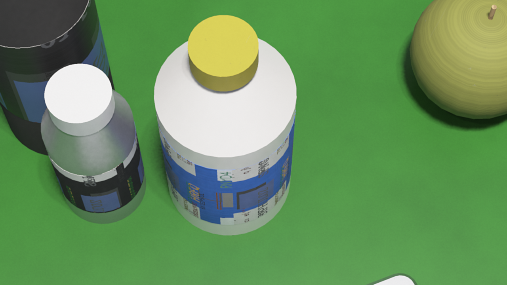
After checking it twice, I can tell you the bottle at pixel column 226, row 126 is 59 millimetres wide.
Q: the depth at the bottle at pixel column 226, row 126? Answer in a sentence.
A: Relative to the camera, the bottle at pixel column 226, row 126 sits at a depth of 481 millimetres.
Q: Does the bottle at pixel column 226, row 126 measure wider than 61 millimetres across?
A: no
